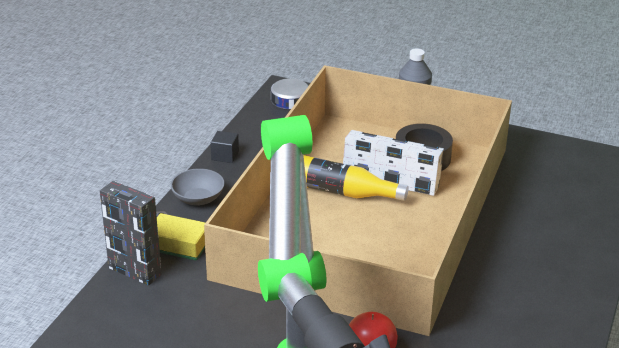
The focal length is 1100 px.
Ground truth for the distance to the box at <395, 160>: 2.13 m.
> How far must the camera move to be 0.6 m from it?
1.53 m.
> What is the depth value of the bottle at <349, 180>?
2.1 m.
